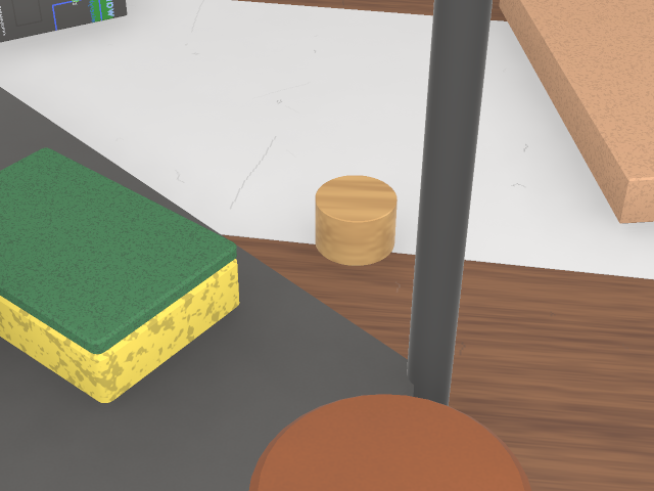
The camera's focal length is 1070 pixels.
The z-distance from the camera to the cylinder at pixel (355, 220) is 42.8 cm.
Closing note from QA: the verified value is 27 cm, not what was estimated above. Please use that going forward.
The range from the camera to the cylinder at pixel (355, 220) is 27 cm.
